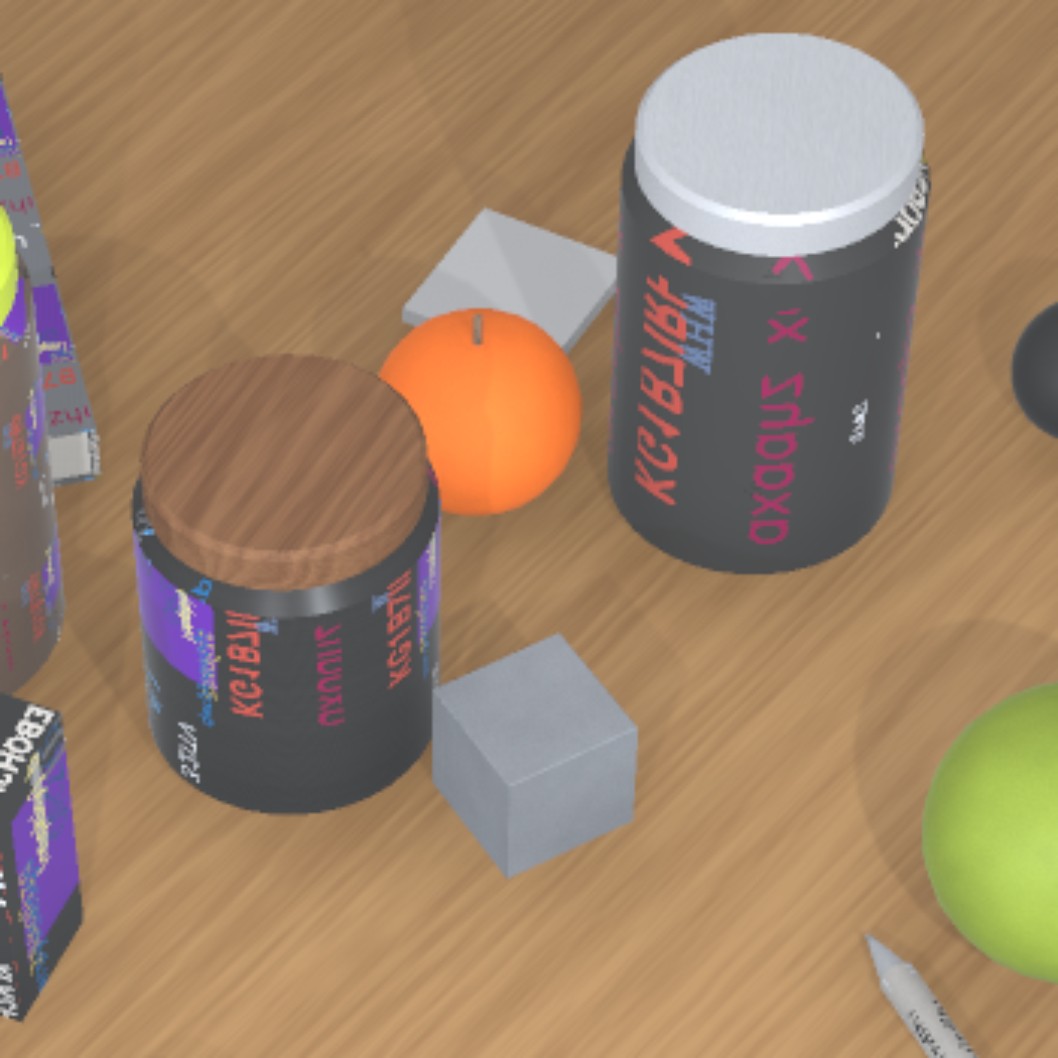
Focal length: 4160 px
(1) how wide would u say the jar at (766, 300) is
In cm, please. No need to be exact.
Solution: about 8 centimetres
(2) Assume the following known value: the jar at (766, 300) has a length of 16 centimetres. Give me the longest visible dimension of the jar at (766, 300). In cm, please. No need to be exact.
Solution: 16 centimetres
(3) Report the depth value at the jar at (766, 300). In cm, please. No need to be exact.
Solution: about 116 centimetres
